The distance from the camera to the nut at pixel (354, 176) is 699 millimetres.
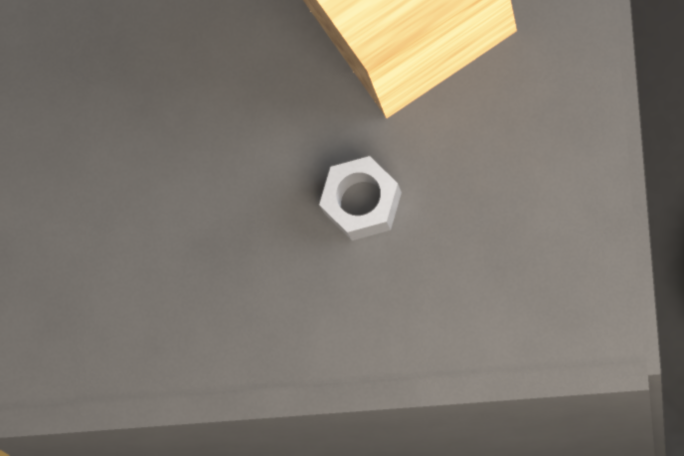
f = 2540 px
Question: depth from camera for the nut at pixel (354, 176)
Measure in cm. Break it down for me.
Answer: Distance from the camera = 69.9 cm (your figure)
There's nothing to calculate: the depth is 69.9 cm.
